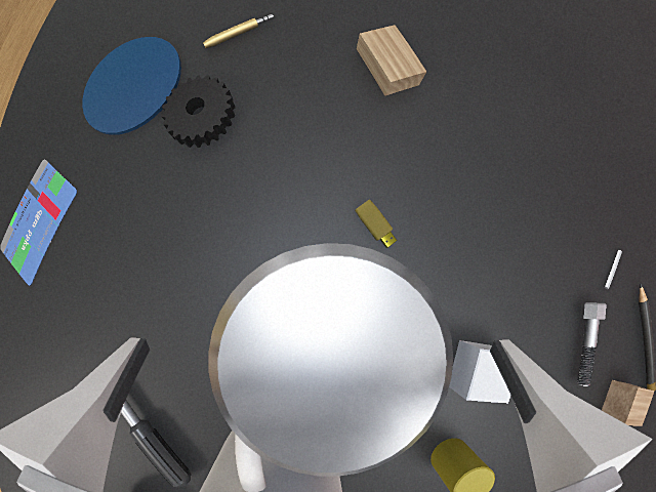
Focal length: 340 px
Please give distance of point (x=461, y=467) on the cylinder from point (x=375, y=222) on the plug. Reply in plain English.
Roughly 15.8cm in a straight line.
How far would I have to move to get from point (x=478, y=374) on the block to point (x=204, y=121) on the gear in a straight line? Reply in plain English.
About 22.2cm.
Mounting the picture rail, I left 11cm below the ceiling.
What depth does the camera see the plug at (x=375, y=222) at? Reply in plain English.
Around 20cm.
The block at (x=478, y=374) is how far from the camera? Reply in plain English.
17cm, roughly.
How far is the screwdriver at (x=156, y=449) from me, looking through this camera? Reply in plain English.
Roughly 17.1cm.
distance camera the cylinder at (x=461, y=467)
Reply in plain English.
The camera is 15.9cm from the cylinder at (x=461, y=467).
